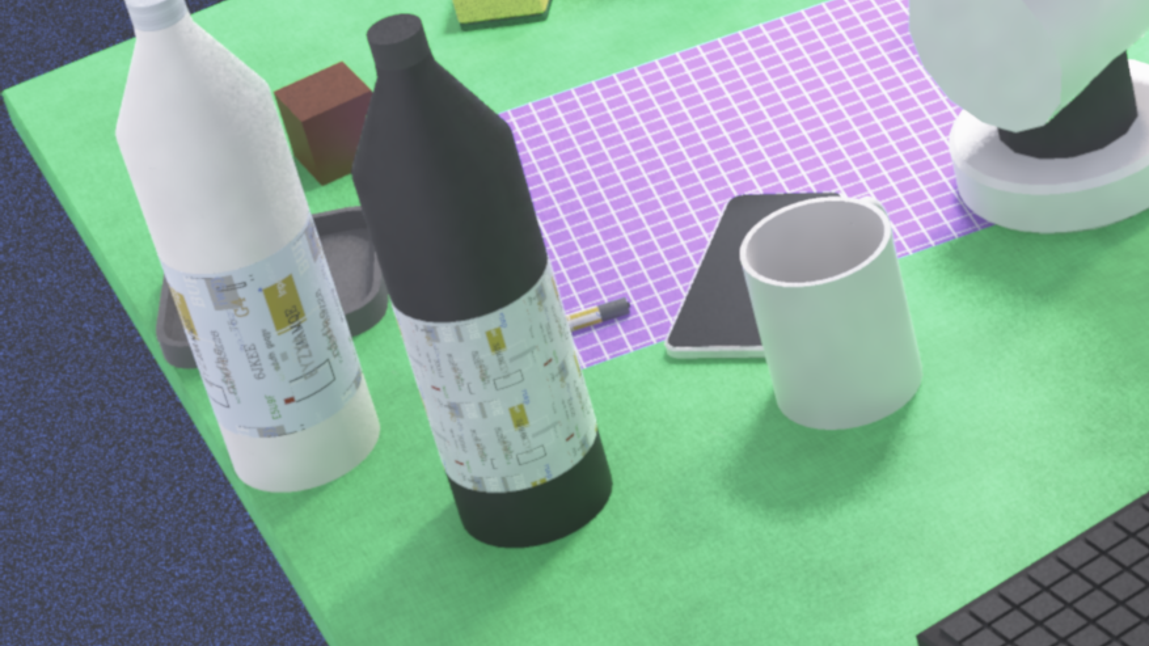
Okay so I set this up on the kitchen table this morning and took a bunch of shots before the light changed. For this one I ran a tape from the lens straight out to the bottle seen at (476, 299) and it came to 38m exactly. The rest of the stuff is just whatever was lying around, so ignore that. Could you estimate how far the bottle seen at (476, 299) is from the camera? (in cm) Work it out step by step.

38m can't be right, so I'll go by the picture.
Real span ≈ 8.6 cm
Endpoints: (392, 303), (547, 254)
Span in the image = √((547 − 392)² + (303 − 254)²) = 163 px
Focal length ≈ 3840 px
Distance = focal length × real span ÷ span in the image = 3840 × 8.6 ÷ 163 = 202.6 cm
